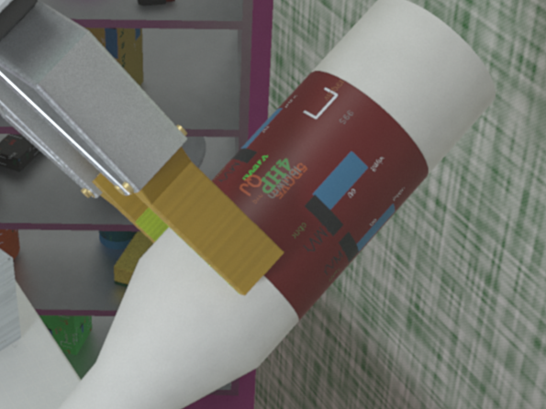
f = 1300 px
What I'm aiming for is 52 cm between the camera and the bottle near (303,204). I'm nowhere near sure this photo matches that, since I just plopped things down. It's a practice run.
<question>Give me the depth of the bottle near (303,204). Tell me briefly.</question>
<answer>The depth of the bottle near (303,204) is 46.8 cm.</answer>
